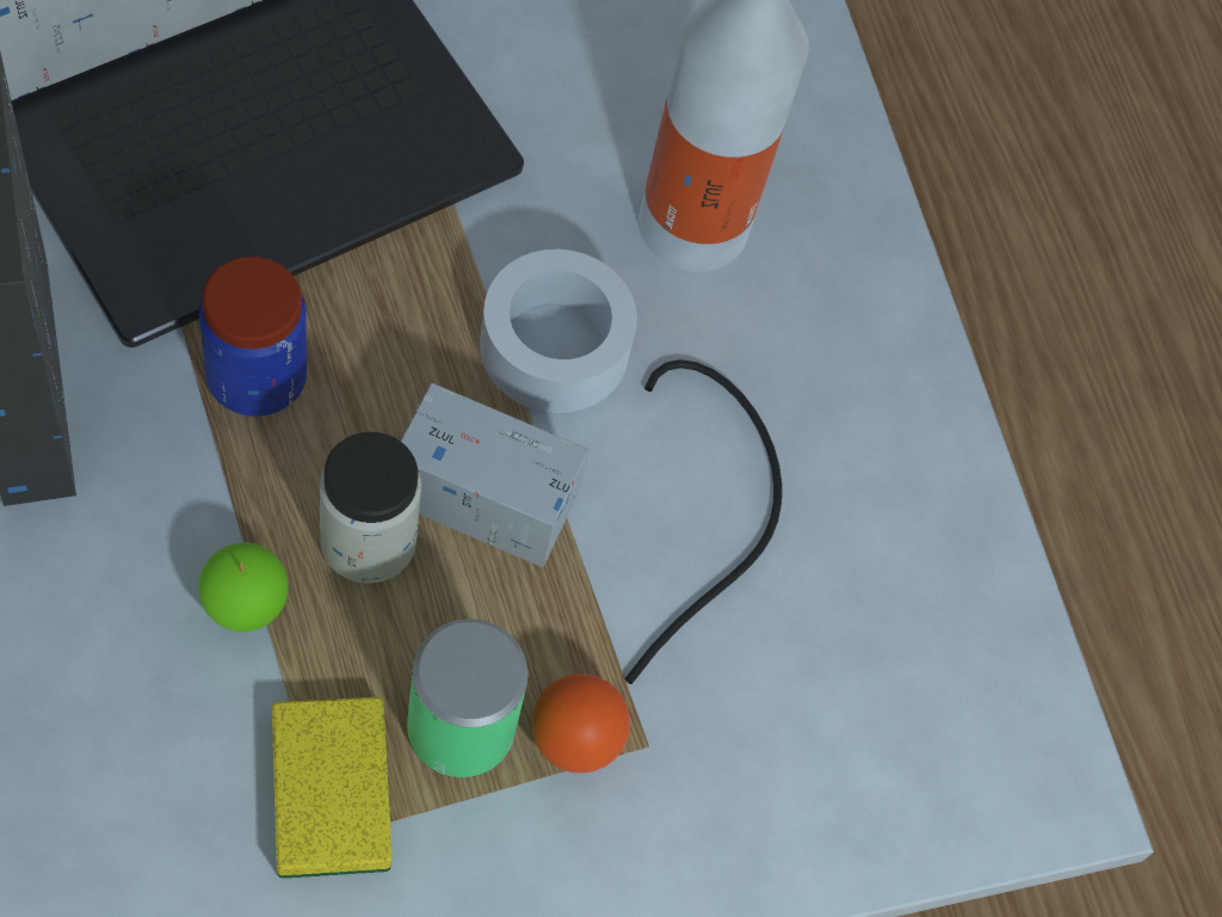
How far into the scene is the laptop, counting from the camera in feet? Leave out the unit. 5.3
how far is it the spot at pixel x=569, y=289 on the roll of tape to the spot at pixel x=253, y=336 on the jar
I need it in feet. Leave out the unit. 0.9
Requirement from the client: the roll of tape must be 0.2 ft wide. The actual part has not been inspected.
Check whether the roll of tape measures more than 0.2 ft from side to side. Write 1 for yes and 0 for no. 1
